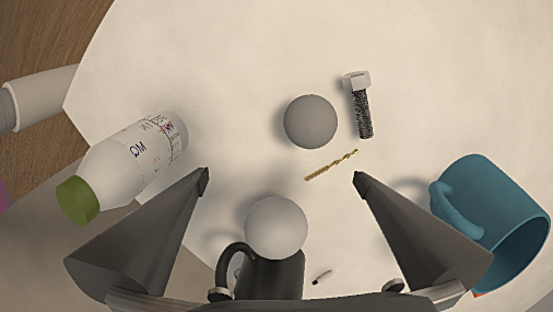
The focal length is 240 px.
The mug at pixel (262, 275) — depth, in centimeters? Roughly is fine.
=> roughly 21 cm
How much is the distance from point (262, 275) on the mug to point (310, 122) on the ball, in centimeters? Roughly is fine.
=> roughly 15 cm
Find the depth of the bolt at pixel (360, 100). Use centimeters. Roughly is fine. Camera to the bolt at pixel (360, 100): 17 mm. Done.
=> 17 mm can't be right. It looks like about 17 cm.
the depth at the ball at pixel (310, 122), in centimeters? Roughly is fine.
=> roughly 15 cm
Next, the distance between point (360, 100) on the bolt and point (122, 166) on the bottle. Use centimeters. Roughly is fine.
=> roughly 17 cm
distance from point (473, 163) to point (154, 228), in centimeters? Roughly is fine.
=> roughly 24 cm
